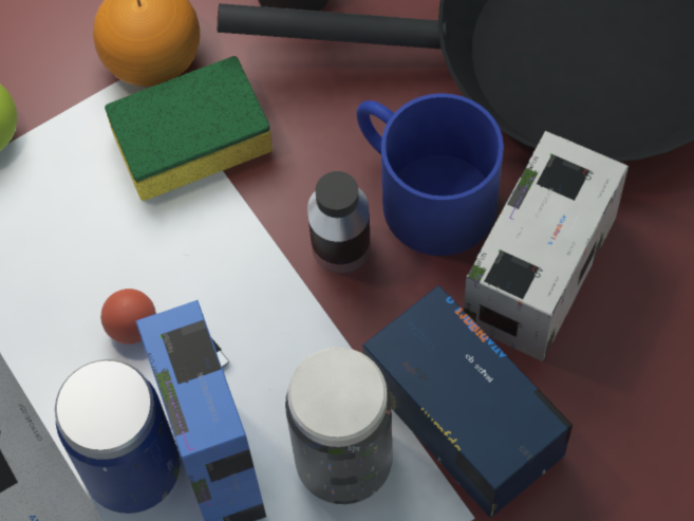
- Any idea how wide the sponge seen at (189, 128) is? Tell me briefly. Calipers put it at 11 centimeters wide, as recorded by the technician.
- 11 centimeters
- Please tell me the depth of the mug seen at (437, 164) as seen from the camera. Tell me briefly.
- That's 129 centimeters.
